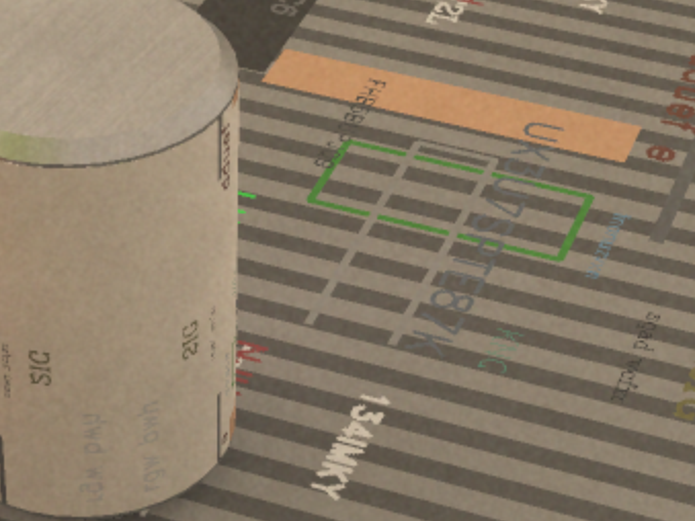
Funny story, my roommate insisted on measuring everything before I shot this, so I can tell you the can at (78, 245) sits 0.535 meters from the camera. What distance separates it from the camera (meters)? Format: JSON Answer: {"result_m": 0.535}
